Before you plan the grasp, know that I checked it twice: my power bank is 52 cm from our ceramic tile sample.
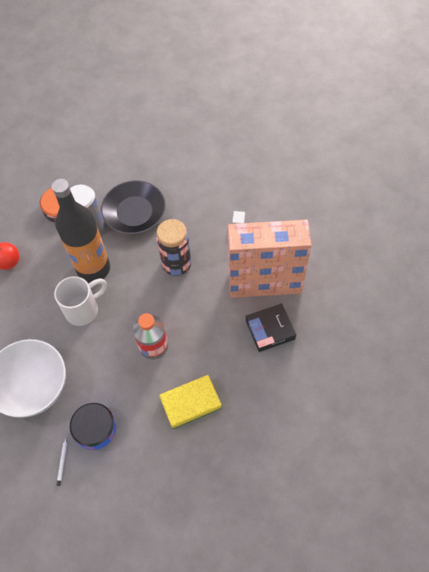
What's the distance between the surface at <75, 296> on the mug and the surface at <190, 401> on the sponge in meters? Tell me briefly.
Approximately 0.351 metres.
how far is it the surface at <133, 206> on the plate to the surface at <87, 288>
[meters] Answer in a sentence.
They're about 0.259 metres apart.
